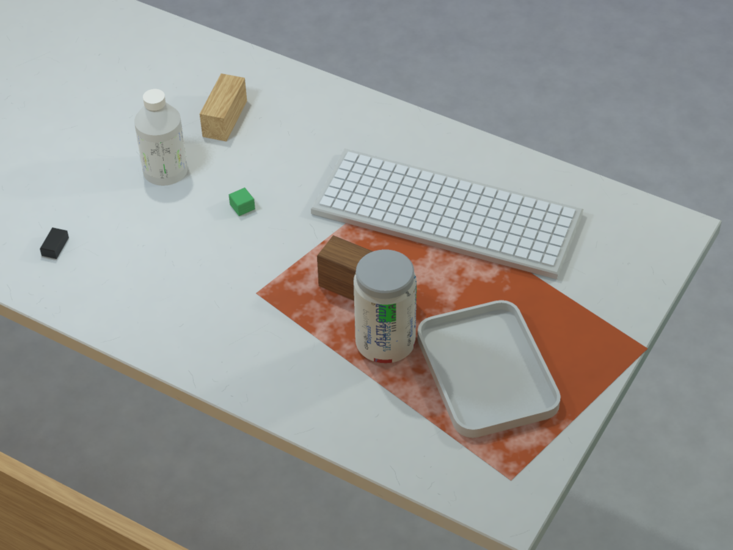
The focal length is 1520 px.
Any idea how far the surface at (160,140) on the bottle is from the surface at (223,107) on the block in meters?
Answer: 0.14
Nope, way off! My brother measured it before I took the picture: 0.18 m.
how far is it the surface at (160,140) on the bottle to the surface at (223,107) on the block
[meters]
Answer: 0.18
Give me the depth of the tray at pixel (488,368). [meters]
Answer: 2.44
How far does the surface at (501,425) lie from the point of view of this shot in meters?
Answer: 2.35
